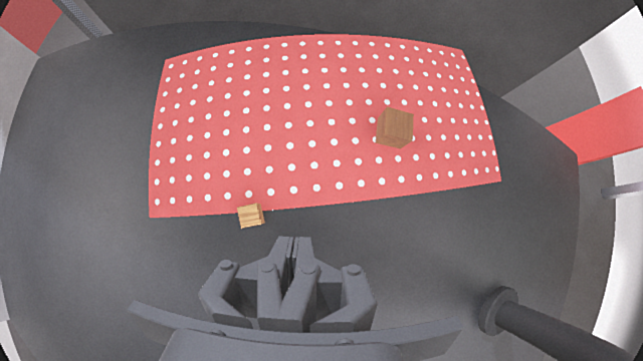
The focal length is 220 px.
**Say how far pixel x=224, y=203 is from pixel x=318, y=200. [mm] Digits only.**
115

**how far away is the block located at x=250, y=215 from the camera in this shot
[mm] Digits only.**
231

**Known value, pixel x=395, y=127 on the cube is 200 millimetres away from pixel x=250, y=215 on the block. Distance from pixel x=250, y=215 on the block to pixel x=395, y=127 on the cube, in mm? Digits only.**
200

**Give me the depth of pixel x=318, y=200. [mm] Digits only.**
277

